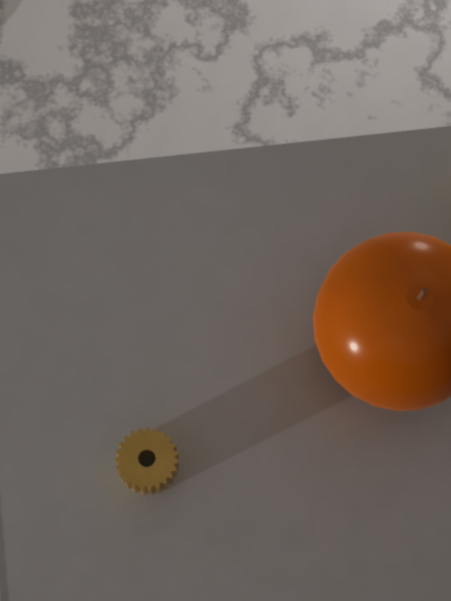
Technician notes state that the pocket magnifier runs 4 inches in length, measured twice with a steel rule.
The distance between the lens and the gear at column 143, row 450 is 18.5 inches.
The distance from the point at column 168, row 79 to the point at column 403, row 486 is 25.9 inches.
